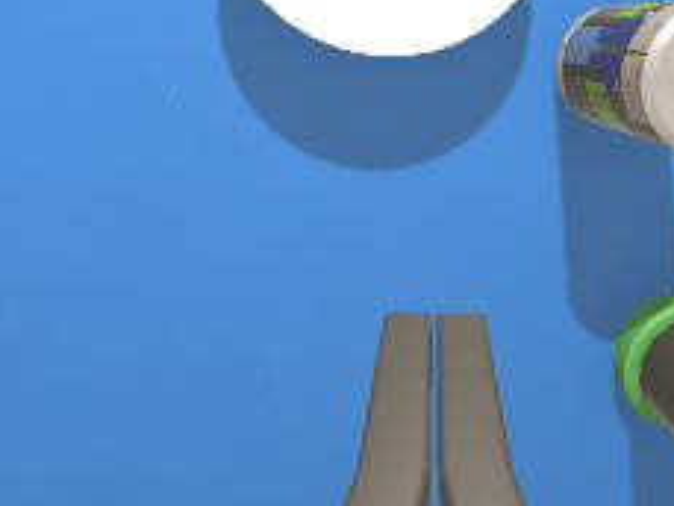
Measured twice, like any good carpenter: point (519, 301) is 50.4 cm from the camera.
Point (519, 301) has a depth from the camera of 50.4 cm.
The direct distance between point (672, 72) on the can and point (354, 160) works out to 22.1 cm.
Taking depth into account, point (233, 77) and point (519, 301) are 27.4 cm apart.
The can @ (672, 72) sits 31.7 cm from the camera.
